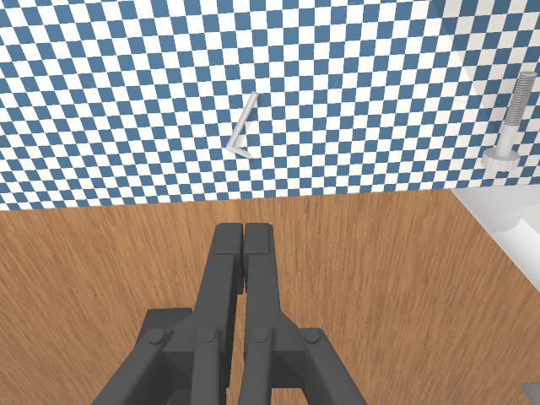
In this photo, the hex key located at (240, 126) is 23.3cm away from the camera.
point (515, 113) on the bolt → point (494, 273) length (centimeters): 155.4
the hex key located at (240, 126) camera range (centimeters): 23.3
